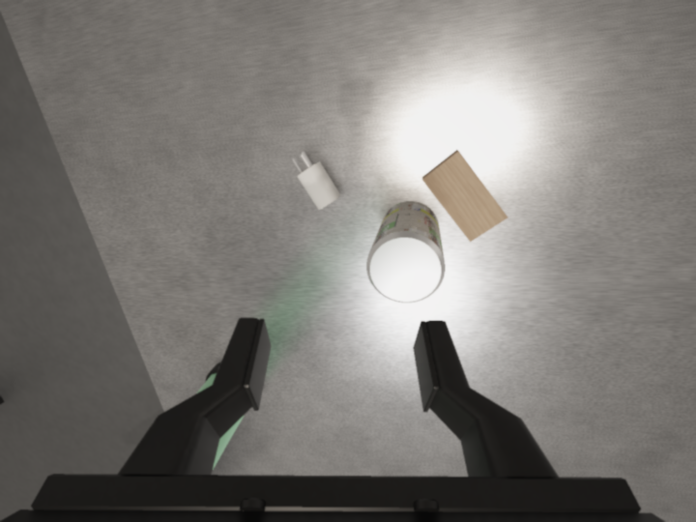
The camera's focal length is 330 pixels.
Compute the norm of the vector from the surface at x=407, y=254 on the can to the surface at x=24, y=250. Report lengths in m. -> 2.322
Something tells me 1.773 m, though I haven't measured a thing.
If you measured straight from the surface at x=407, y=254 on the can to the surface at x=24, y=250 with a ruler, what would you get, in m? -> 2.322
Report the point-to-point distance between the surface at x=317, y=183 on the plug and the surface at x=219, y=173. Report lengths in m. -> 0.137
